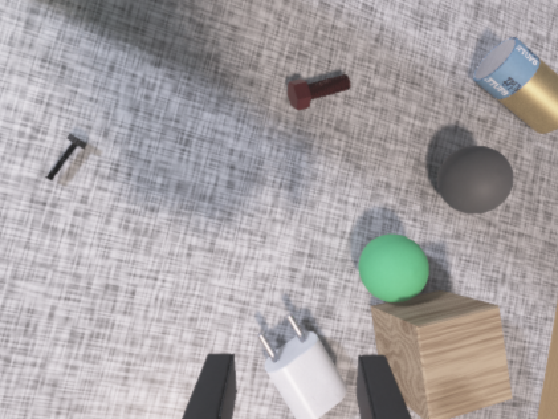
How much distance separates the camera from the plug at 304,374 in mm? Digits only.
209

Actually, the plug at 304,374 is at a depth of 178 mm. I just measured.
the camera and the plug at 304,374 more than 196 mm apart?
No.

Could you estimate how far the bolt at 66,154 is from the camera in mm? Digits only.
173

